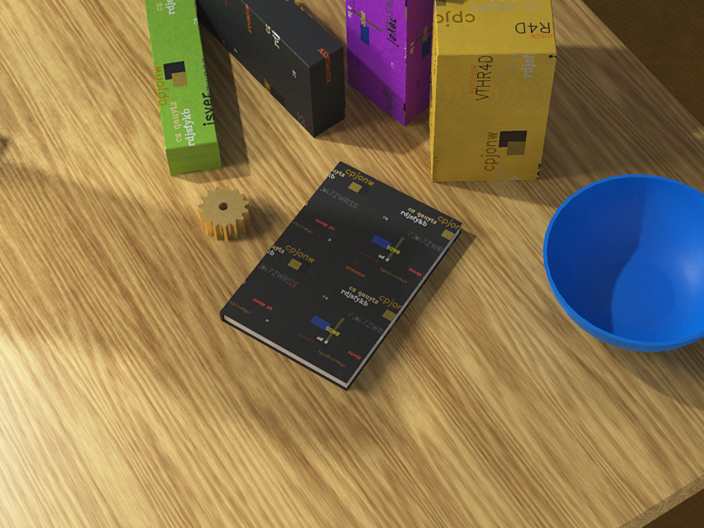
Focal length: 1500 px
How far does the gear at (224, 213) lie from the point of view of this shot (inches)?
49 inches
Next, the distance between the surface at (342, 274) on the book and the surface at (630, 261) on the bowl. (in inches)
9 inches
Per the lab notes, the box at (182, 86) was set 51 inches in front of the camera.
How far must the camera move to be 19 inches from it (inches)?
32 inches
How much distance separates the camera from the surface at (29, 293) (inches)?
48 inches
